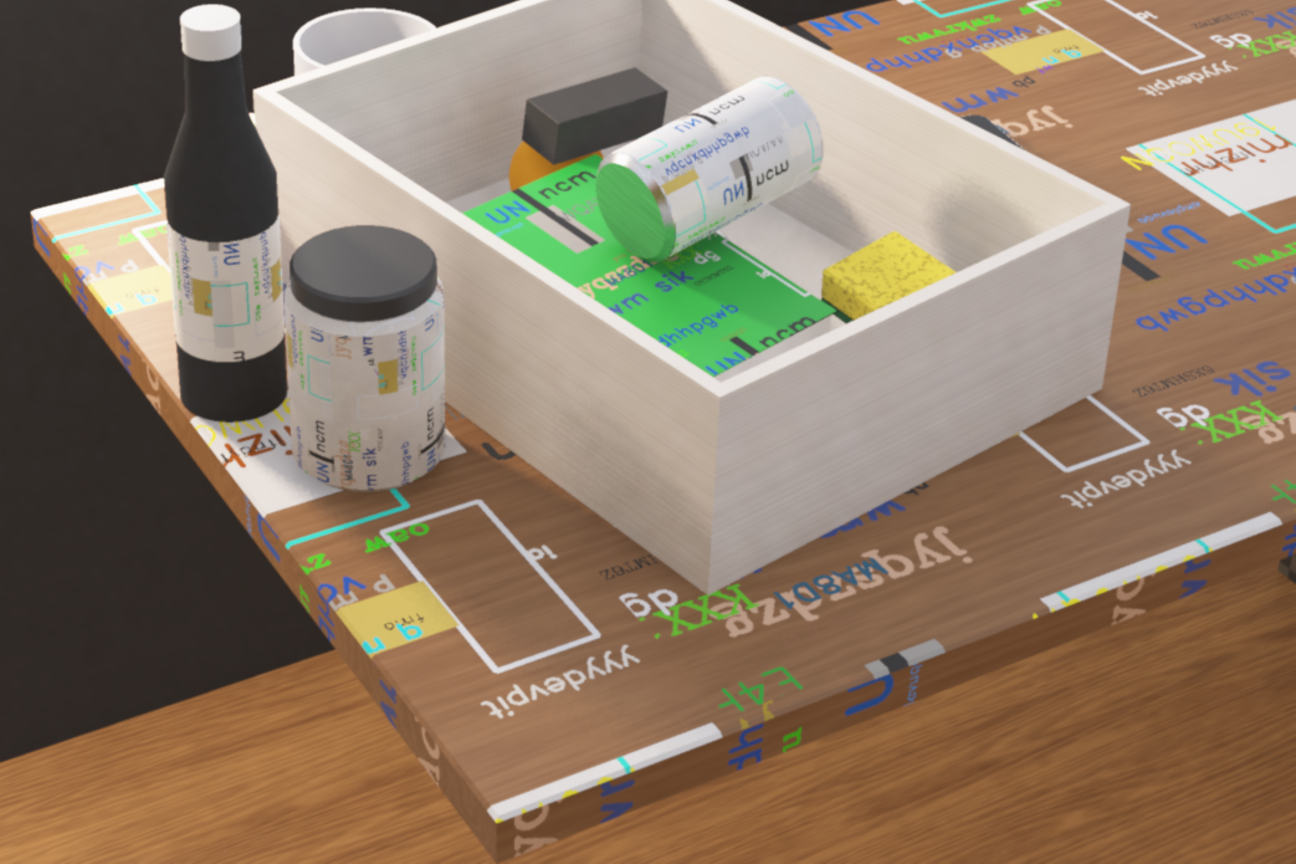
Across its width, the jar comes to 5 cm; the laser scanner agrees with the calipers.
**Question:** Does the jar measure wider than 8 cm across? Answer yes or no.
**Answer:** No

